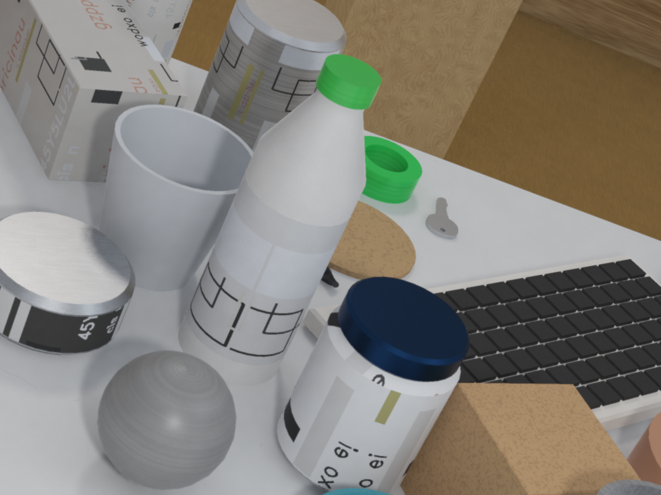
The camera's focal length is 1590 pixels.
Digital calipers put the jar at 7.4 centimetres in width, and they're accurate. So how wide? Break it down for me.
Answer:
True span = 7.4 cm, as given
Answer: 7.4 cm
